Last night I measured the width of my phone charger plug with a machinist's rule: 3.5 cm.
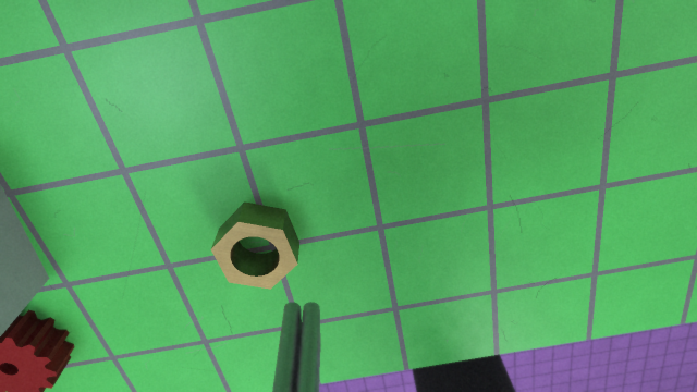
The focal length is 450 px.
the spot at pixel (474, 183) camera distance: 20.1 cm
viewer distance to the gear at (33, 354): 21.4 cm
